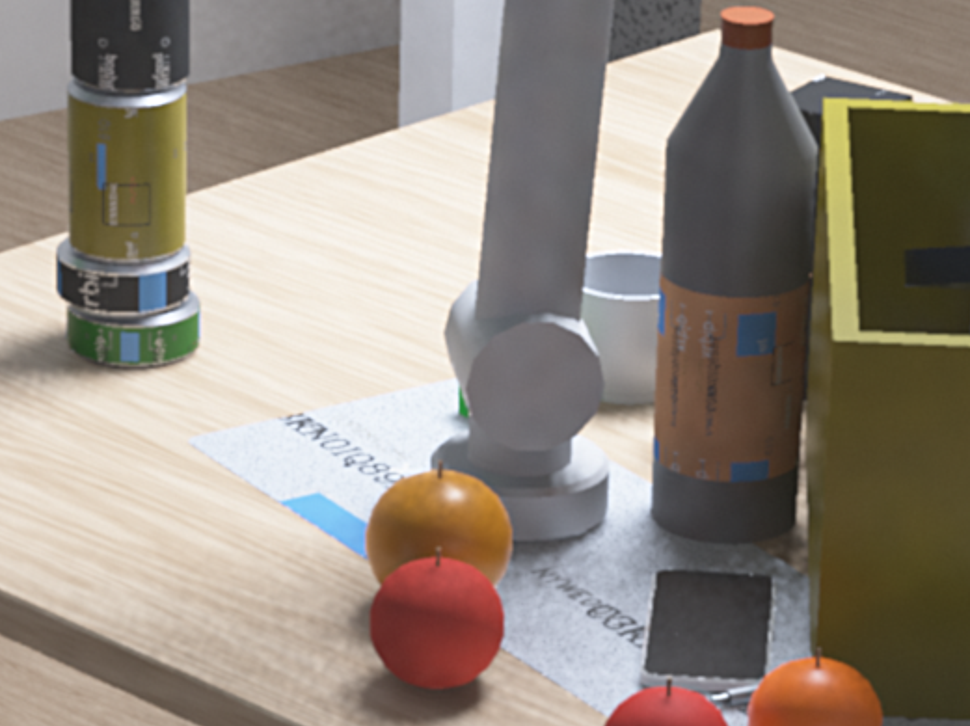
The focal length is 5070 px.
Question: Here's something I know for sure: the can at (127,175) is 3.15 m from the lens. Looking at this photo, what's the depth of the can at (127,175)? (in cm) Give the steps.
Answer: Distance from the camera ~ 315.0 cm (your figure)
No estimate is needed, so the answer is 315.0 cm.
